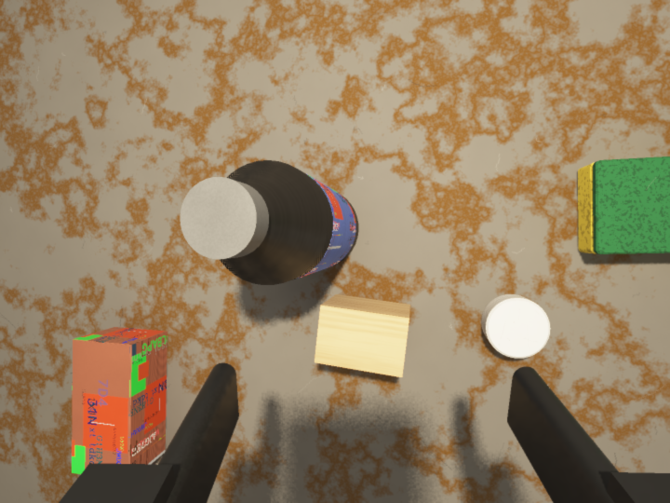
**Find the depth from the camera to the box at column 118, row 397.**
0.299 m

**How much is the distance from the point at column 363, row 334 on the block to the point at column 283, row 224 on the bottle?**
0.111 m

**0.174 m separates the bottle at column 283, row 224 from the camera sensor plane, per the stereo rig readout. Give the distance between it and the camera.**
0.174 m

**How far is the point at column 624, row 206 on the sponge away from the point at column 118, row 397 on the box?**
0.356 m

